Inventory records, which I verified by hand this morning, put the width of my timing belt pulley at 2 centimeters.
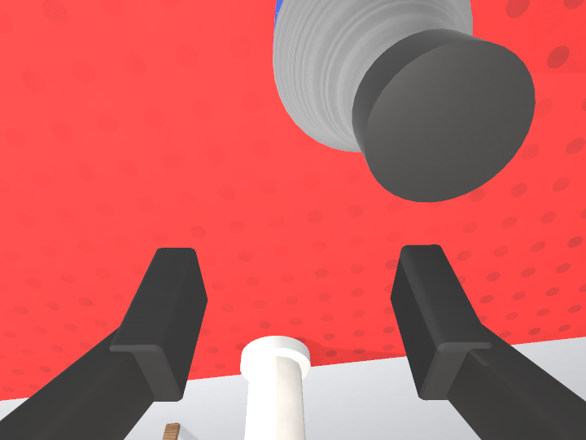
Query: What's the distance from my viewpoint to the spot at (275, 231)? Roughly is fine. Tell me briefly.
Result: 33 centimeters from the camera.
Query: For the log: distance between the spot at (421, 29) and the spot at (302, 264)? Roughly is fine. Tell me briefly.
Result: Estimated: 30 centimeters.
